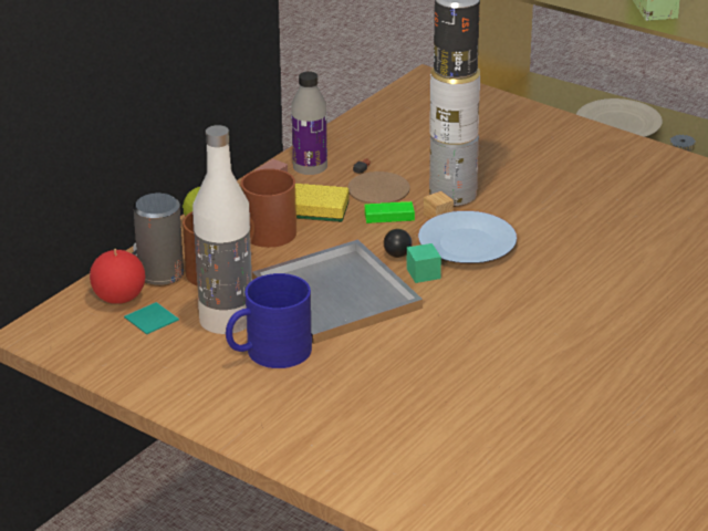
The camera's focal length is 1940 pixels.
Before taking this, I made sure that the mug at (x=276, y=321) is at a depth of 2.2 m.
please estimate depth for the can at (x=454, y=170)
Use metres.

2.51

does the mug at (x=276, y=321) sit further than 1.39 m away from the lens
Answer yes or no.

yes

